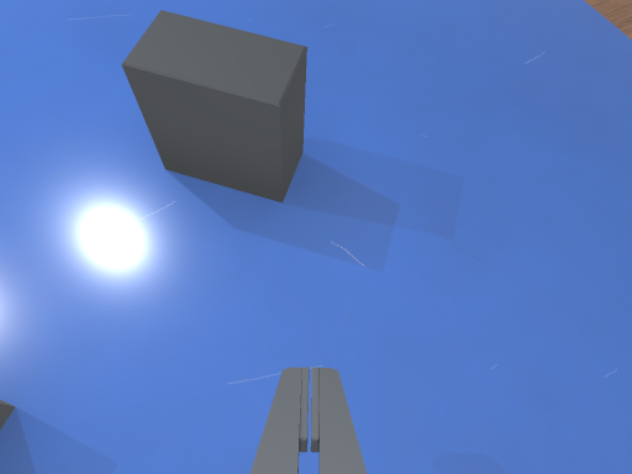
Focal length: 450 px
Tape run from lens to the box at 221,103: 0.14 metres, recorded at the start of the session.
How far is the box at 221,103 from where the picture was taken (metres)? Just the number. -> 0.14
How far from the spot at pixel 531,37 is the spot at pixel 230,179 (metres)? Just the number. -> 0.181
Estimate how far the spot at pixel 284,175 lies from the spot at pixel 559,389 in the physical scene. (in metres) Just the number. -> 0.123
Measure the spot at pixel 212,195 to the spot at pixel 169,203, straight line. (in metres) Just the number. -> 0.017
